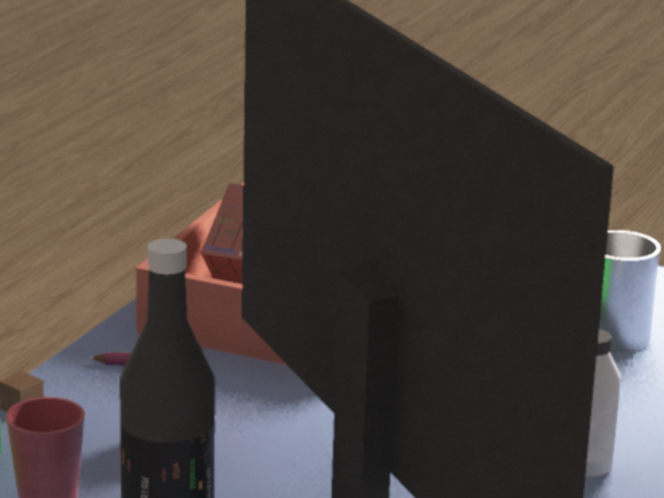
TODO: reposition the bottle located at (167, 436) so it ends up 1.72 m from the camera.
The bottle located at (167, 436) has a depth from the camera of 1.56 m.
